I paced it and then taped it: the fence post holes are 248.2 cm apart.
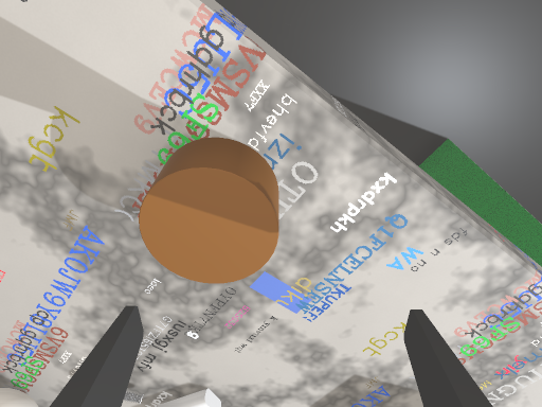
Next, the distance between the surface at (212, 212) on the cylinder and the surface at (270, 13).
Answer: approximately 80.4 cm
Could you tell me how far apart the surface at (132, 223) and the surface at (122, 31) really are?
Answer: approximately 8.2 cm
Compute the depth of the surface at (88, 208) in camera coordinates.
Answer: approximately 16.9 cm
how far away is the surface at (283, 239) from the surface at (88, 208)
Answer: approximately 9 cm
